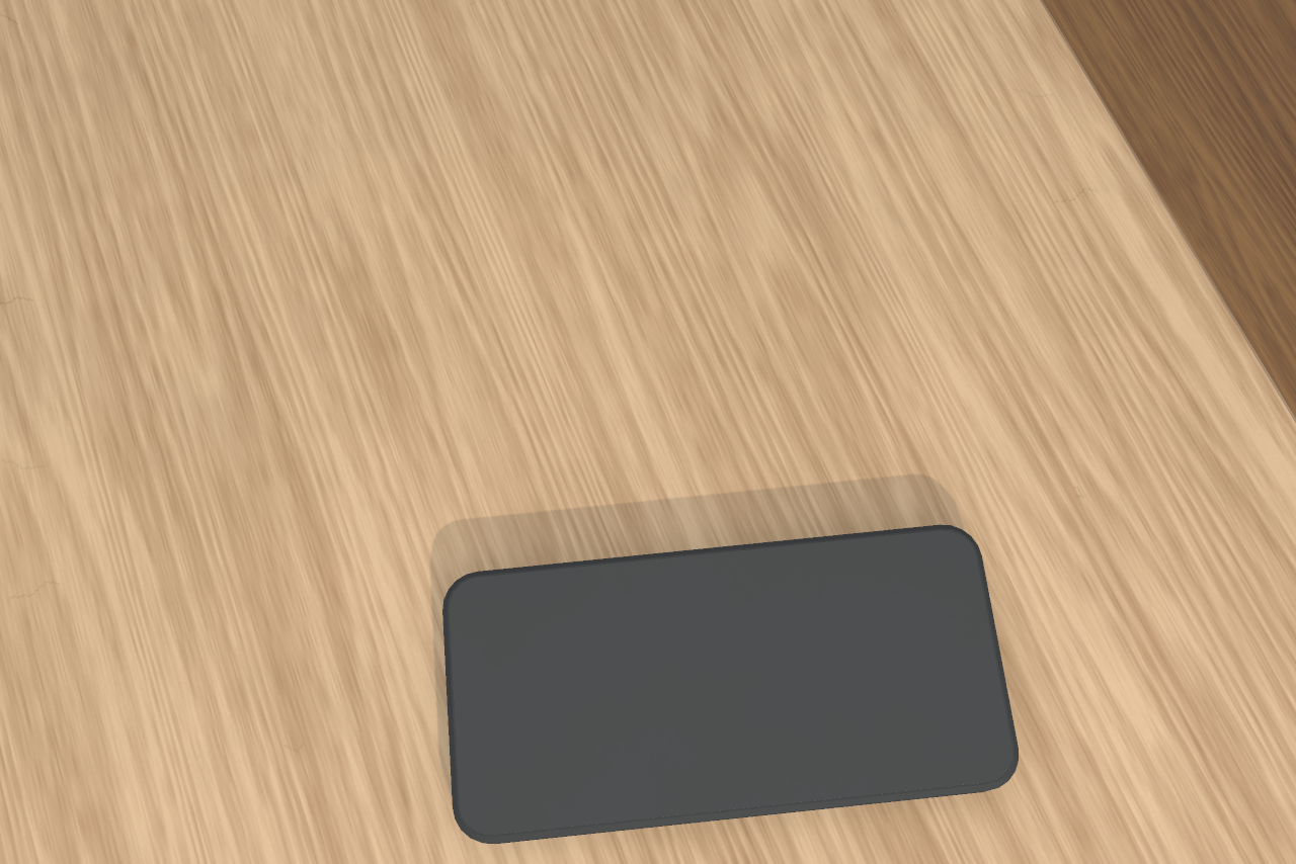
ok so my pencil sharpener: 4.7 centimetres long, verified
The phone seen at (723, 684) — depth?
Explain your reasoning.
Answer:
Physical size ≈ 14.2 cm
Edges: (447, 711), (999, 653)
Size in the image = √((999 − 447)² + (711 − 653)²) = 555 px
Focal length ≈ 1310 px
Distance from the camera = focal length × physical size / size in the image = 1310 × 14.2 / 555 = 33.5 cm
